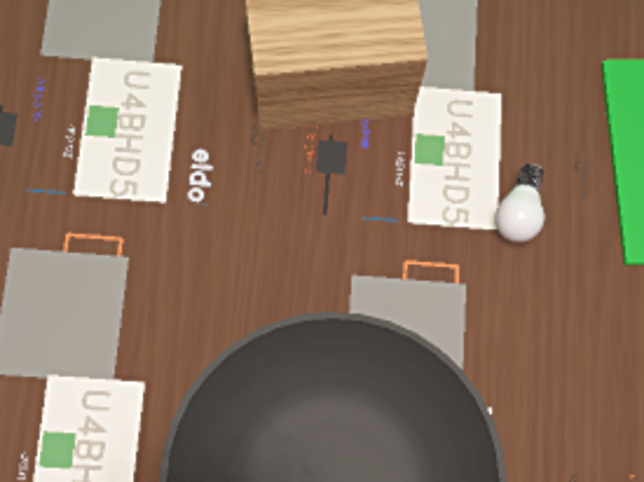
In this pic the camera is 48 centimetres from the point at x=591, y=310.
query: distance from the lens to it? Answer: 48 centimetres
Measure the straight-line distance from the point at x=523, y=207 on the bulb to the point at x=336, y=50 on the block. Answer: ~12.6 centimetres
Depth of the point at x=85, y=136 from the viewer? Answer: ~50.6 centimetres
